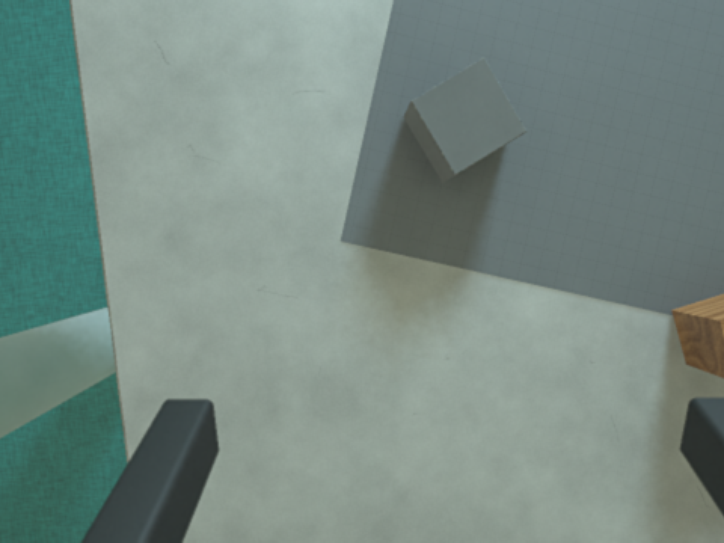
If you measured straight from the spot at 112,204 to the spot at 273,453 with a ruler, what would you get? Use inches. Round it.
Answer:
7
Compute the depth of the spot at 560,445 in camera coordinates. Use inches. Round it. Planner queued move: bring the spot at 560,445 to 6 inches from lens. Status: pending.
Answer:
16
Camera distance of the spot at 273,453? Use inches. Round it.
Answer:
15
